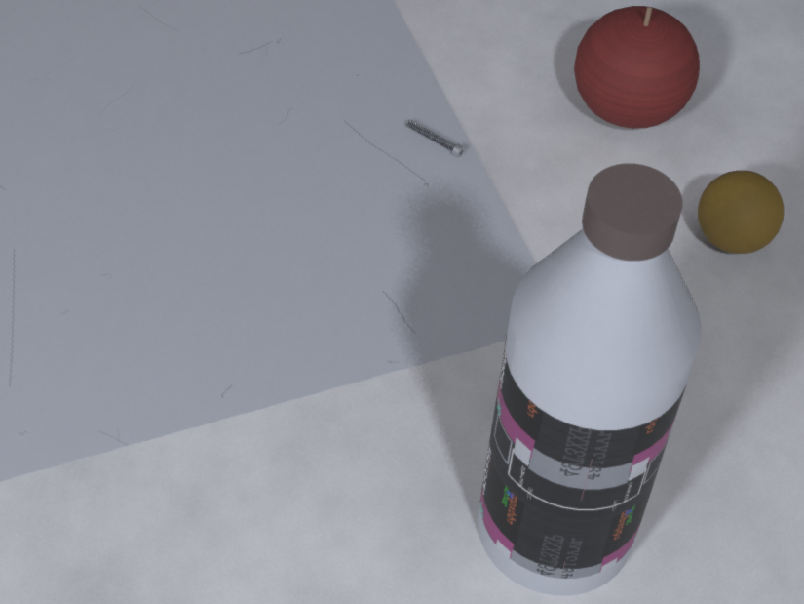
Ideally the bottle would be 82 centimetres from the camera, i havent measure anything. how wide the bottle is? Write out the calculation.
Depth ≈ 54.0 cm
Endpoints: (504, 350), (678, 406)
Apparent size = √((678 - 504)² + (406 - 350)²) = 183 px
Focal length ≈ 1540 px
Real size = depth × apparent size / focal length = 54.0 × 183 / 1540 = 6.4 cm
